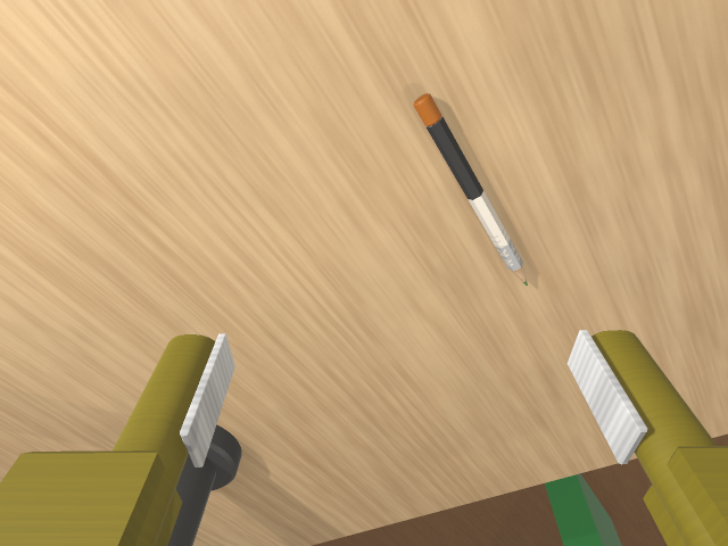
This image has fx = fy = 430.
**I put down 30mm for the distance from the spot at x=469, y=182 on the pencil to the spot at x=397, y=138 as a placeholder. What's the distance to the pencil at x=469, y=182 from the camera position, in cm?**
22.7 cm.

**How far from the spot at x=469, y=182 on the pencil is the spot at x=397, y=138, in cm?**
4.4 cm.

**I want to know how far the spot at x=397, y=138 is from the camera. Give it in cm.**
22.4 cm.

